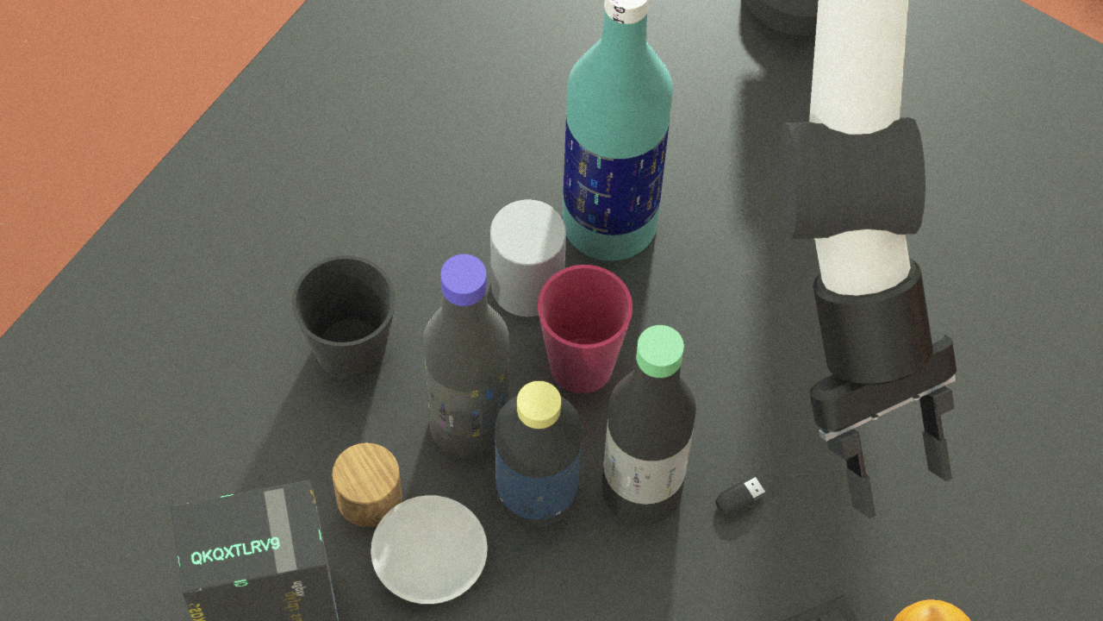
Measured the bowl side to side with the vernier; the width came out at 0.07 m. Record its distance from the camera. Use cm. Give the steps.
Actual size ~ 7.0 cm (your figure)
Opposite edges: (389, 589), (469, 509)
Size in the image = sqrt((469 - 389)**2 + (589 - 509)**2) = 113 px
Focal length ~ 2160 px
Distance = focal length * actual size / size in the image = 2160 * 7.0 / 113 = 133.8 cm
